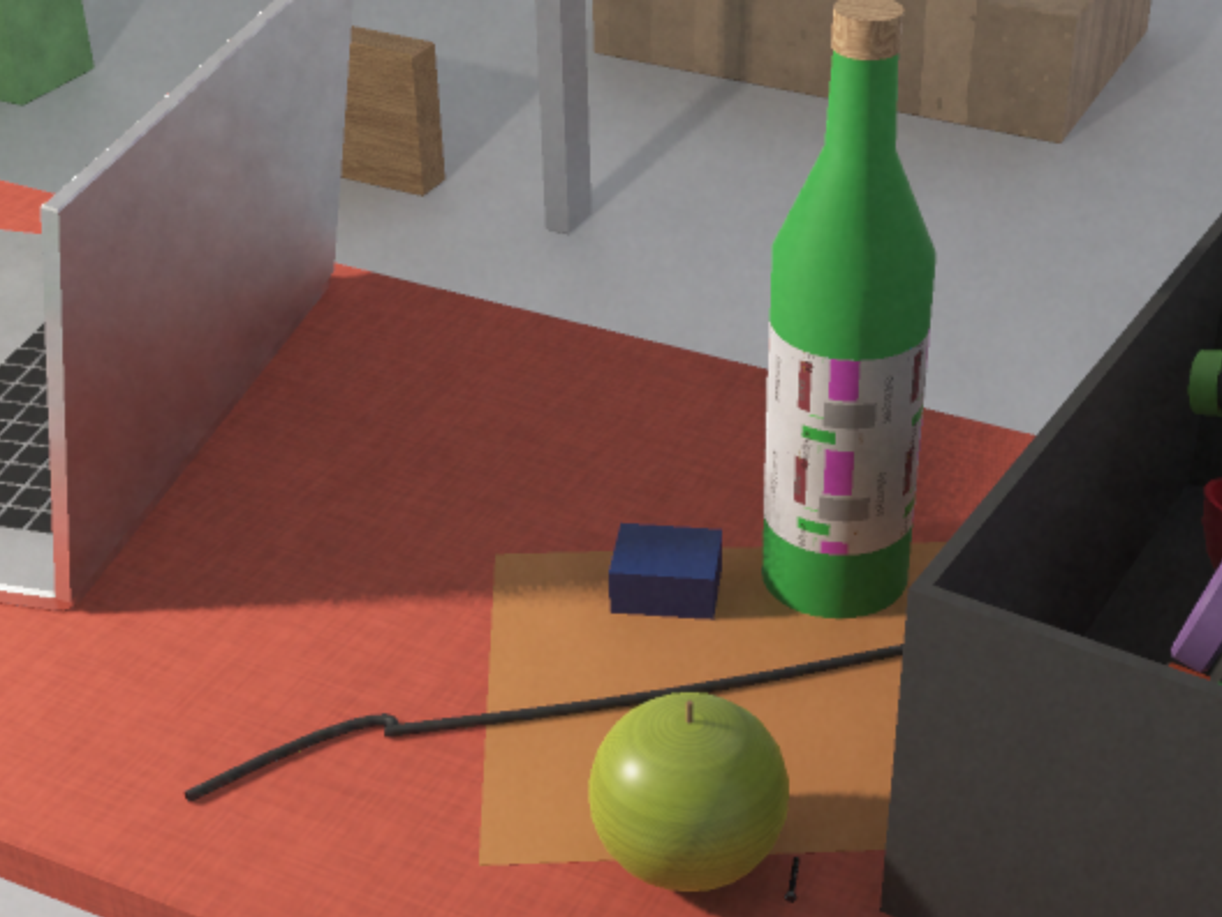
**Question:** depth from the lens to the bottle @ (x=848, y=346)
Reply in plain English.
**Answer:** Somewhere near 0.87 meters.

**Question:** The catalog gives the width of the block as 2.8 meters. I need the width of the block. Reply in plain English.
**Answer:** 2.8 meters can't be right. It looks like about 0.055 meters.

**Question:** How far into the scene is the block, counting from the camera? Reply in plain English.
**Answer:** Somewhere near 0.951 meters.

